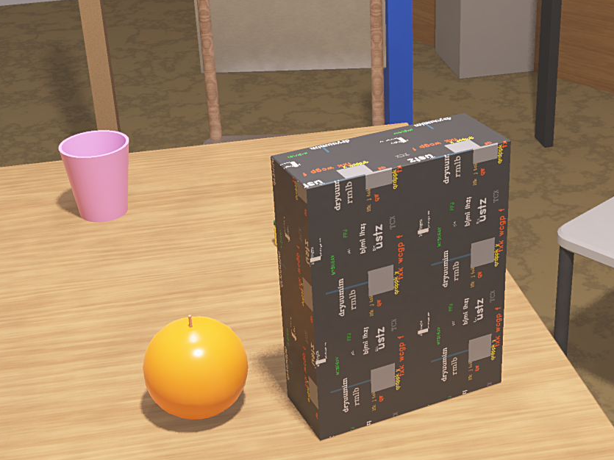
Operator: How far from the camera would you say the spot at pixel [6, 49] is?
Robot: ~4771mm
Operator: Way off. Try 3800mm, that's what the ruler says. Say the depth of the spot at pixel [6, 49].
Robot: 3800mm
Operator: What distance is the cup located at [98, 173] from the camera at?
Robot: ~913mm
